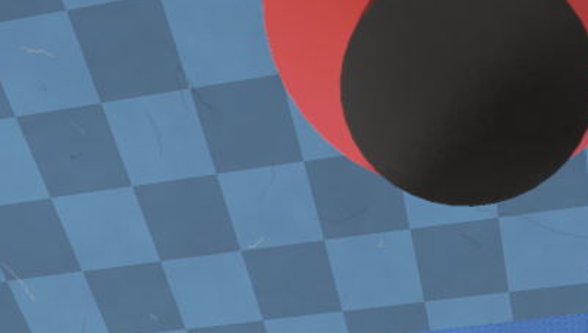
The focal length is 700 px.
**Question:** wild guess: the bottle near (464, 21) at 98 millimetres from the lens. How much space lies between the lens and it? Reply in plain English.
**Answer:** The camera is separated from the bottle near (464, 21) by 77 millimetres.

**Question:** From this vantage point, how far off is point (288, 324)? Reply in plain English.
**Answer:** Along the camera's viewing axis, point (288, 324) is 276 millimetres out.

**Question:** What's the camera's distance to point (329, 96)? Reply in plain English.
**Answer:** The range from the camera to point (329, 96) is 114 millimetres.

